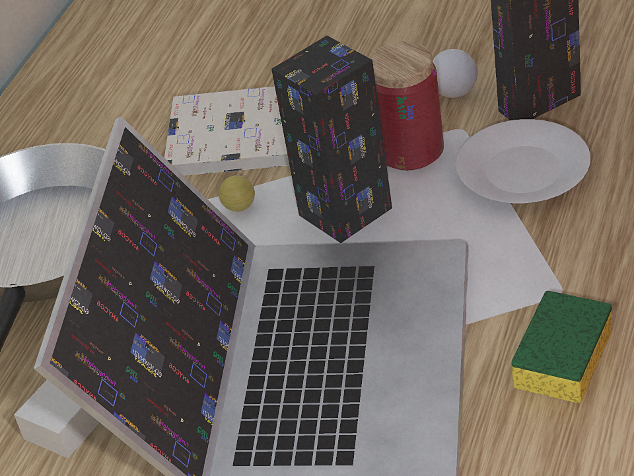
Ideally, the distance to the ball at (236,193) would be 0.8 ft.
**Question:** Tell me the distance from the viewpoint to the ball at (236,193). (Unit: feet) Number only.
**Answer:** 5.4

